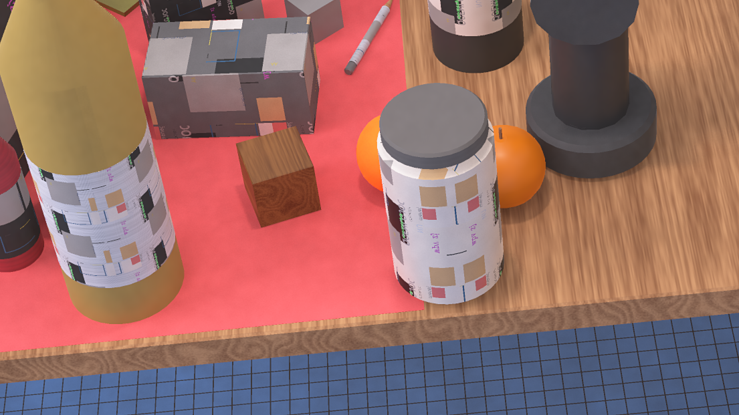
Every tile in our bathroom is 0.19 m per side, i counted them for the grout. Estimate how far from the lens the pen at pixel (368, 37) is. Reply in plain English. 1.67 m or so.
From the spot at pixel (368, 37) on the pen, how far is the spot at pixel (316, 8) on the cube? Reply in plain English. I'd say 0.05 m.
